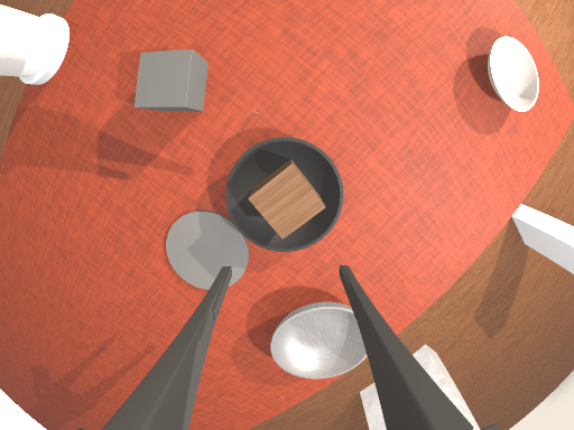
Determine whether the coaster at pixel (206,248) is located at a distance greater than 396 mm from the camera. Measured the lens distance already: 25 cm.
no
